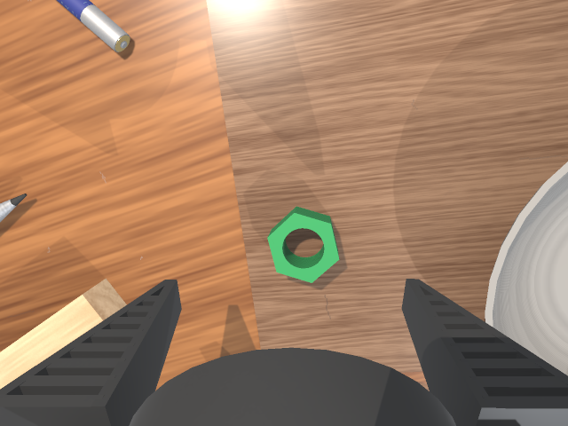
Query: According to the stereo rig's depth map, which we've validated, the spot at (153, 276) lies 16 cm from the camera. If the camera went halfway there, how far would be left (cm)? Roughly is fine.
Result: 8
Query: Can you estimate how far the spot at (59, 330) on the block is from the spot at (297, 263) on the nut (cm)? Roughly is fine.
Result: 10
